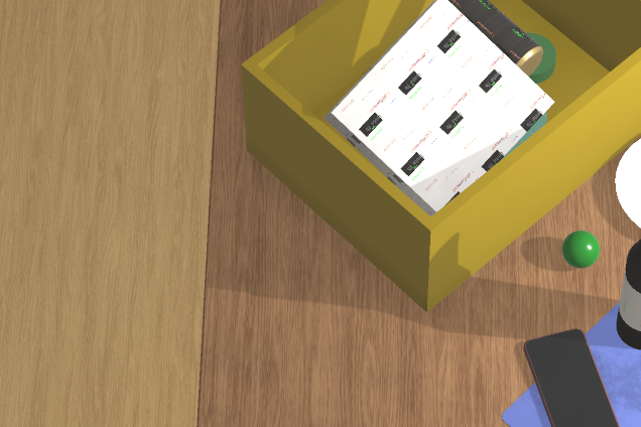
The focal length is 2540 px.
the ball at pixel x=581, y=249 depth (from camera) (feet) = 9.3
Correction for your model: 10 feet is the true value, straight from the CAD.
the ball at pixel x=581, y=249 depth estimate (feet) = 10
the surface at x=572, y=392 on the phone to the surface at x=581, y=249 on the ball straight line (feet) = 0.6
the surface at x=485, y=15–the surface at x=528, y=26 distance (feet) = 0.5
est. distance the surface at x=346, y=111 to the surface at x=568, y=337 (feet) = 1.2
